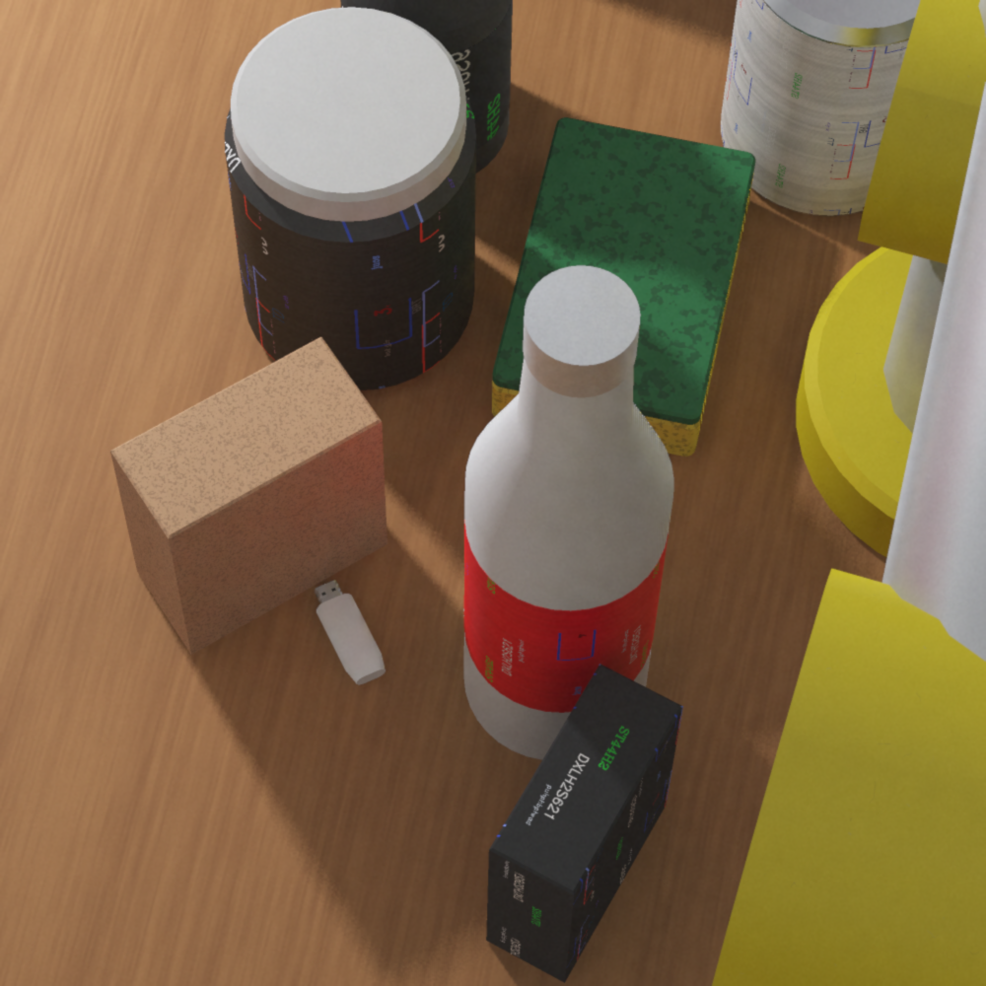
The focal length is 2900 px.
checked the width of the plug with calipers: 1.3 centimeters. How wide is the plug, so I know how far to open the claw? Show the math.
Physical size ≈ 1.3 cm (as stated)
There's nothing to calculate: the width is 1.3 cm.
